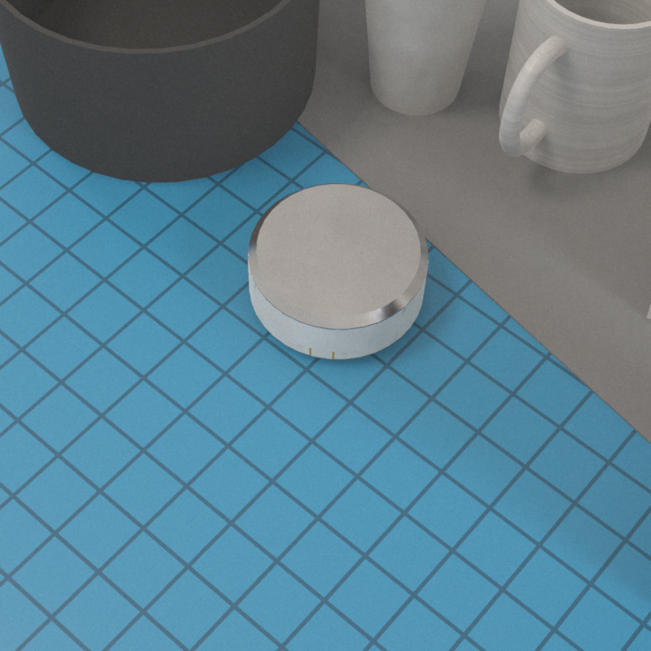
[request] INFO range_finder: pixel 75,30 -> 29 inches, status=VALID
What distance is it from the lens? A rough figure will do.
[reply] It's 29 inches.
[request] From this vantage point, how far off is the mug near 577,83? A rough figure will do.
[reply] It's 25 inches away.
